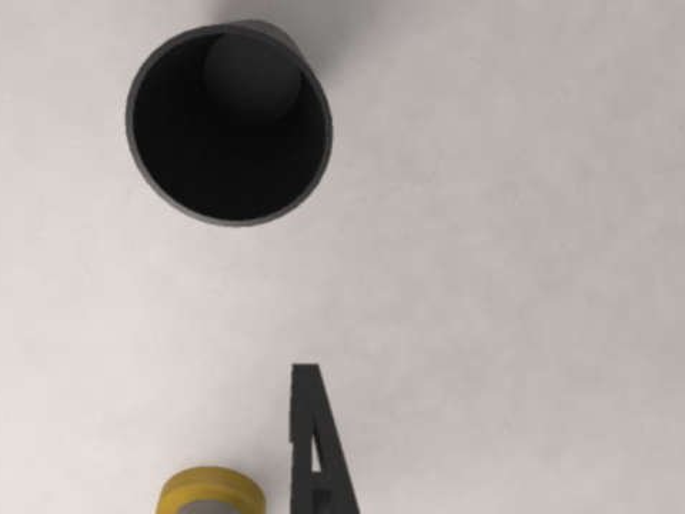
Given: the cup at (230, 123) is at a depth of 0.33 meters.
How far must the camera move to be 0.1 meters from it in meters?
0.23 meters.
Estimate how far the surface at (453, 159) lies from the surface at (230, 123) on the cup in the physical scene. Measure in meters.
0.13 meters.
